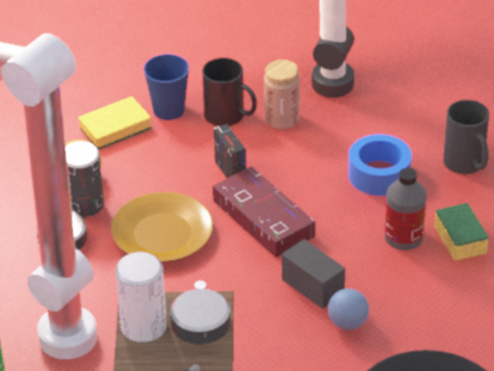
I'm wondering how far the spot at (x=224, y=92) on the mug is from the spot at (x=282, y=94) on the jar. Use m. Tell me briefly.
~0.1 m
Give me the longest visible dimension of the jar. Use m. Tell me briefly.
Somewhere around 0.12 m.
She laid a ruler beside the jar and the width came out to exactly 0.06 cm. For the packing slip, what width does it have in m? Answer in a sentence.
About 0.06 m, going by the photo. Is 0.06 cm a typo?
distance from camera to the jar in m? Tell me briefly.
Looks like 3.19 m.
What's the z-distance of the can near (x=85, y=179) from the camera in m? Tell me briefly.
Roughly 3.03 m.
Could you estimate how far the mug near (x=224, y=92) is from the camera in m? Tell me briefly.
Roughly 3.2 m.
